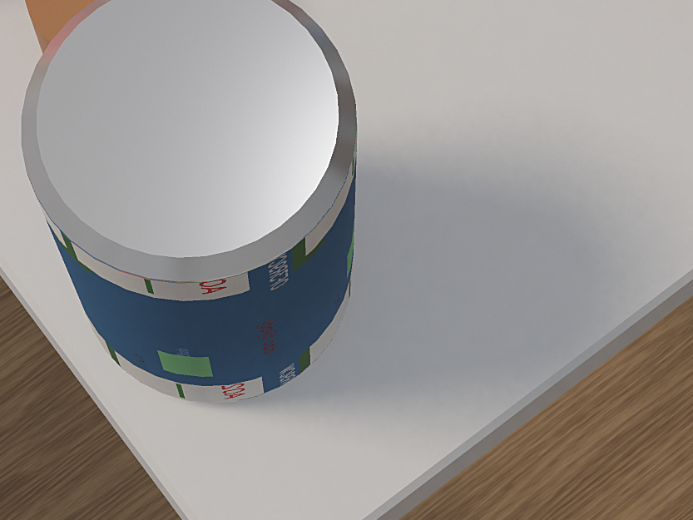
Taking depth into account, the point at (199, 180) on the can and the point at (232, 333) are 50 millimeters apart.
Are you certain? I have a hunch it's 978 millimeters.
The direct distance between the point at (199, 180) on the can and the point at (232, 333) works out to 50 millimeters.
